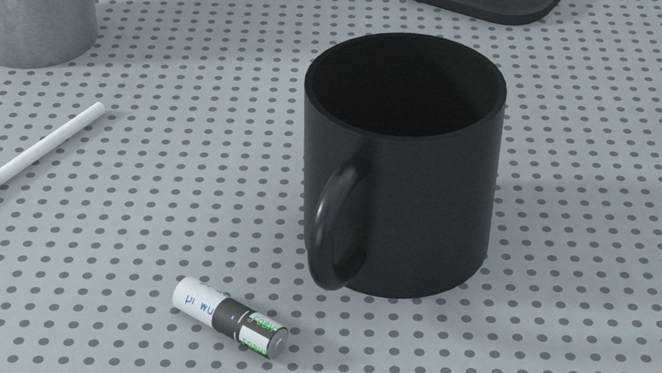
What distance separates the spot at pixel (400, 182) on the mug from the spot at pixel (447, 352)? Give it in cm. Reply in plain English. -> Looks like 7.2 cm.
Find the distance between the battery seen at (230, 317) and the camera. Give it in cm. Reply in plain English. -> Depth: 47.9 cm.
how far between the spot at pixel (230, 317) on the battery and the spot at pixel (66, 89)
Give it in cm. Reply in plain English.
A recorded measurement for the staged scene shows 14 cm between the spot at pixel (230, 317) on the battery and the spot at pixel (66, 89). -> 14 cm
